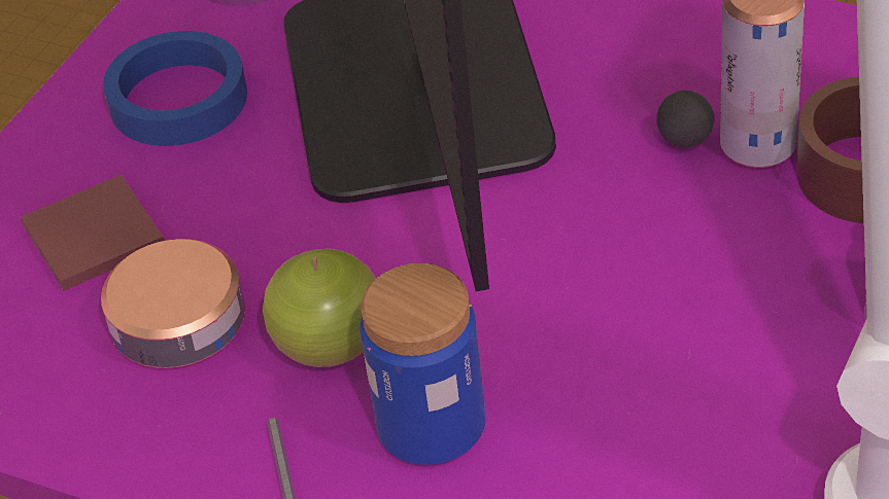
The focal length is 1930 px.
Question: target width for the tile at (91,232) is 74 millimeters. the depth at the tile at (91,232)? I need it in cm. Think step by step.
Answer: Physical size: about 7.1 cm
Edge pixels: (42, 255), (141, 205)
Apparent size = sqrt((141 - 42)^2 + (255 - 205)^2) = 111 px
Depth = focal length * physical size / apparent size = 1930 * 7.1 / 111 = 123.5 cm
